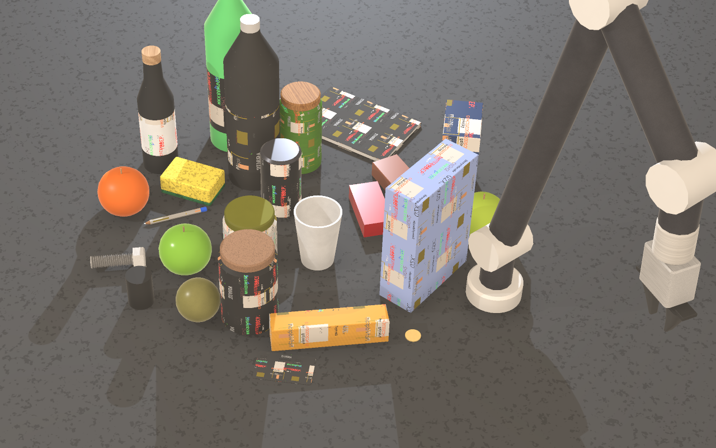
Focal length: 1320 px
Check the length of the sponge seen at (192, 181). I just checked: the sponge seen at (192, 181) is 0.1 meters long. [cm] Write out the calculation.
Actual size = 10.0 cm (given)
So the length is 10.0 cm.
